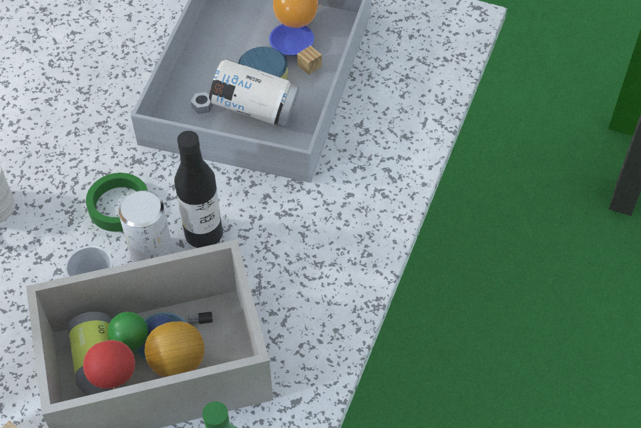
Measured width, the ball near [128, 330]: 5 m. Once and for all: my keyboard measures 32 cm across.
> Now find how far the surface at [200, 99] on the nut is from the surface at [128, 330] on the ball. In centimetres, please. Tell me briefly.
Just about 50 cm.
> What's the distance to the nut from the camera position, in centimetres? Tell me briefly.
About 184 cm from the camera.
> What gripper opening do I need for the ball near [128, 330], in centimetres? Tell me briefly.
Roughly 5 cm. The 5 m figure must have the wrong number or unit.
